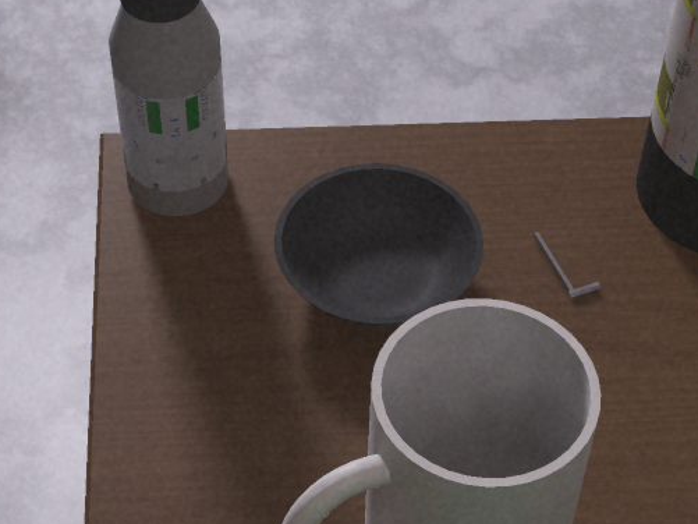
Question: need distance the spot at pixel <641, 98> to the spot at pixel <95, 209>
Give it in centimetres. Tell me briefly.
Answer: Straight line: 60.6 cm.

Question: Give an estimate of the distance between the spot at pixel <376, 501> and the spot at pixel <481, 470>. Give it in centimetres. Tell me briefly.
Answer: About 7.9 cm.

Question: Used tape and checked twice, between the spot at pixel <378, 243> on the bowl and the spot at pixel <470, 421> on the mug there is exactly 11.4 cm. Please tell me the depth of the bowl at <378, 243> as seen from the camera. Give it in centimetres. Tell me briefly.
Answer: The camera is 61.9 cm from the bowl at <378, 243>.

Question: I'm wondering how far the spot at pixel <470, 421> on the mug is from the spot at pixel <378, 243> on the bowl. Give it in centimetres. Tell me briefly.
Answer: You said it's 11.4 cm.

